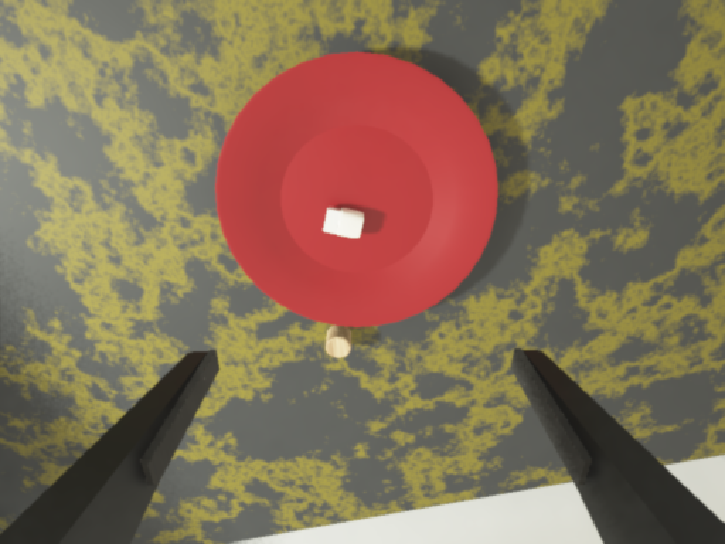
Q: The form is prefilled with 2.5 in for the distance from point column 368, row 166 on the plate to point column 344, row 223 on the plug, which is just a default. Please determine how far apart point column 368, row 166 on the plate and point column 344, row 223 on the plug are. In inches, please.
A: 1.9
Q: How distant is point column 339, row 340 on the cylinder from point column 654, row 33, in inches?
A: 13.4
